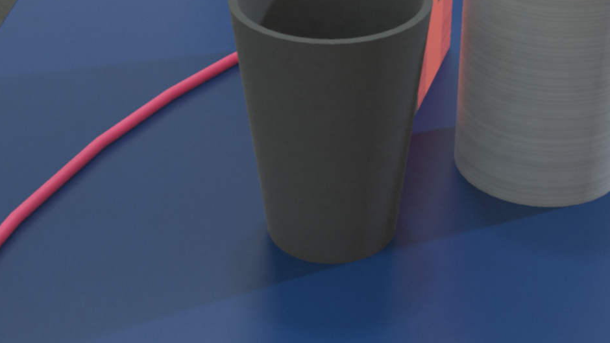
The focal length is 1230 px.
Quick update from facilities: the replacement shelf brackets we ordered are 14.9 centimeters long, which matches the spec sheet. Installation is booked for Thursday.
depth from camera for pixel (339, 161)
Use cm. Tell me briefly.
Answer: 40.6 centimeters from the camera.
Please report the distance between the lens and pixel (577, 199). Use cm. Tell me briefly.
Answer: Roughly 46.3 centimeters from the viewpoint.
